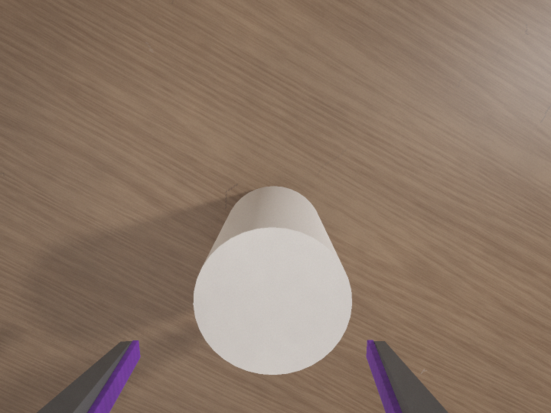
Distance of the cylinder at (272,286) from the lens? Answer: 119 millimetres
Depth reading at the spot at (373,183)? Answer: 193 millimetres
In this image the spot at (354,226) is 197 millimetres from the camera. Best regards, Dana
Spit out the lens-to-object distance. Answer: 197 millimetres
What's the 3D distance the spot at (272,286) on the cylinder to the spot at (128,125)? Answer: 115 millimetres
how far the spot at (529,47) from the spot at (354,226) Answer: 114 millimetres
